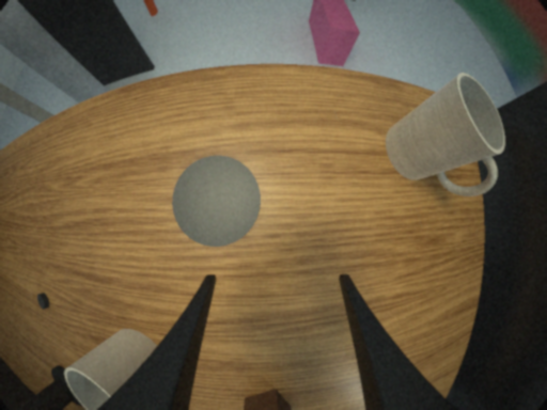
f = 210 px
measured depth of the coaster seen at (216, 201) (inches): 7.3
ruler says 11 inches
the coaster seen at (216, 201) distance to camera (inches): 11
